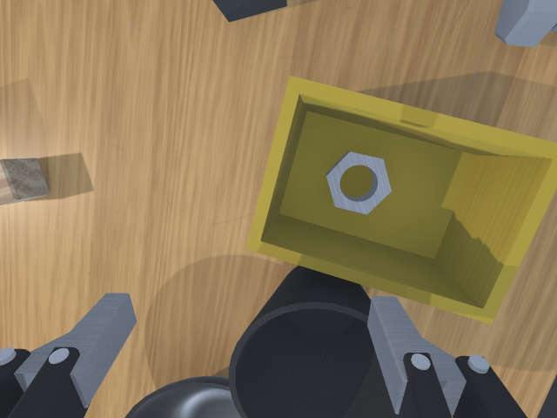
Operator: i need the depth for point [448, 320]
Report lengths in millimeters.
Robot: It's 201 mm away.
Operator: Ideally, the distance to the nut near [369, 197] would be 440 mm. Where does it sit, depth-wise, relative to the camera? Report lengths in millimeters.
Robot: Depth: 175 mm.
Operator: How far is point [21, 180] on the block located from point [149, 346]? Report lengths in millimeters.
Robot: Just about 148 mm.
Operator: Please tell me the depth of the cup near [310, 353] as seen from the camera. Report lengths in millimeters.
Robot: It's 196 mm away.
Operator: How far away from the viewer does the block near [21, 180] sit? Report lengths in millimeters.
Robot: 205 mm from the camera.
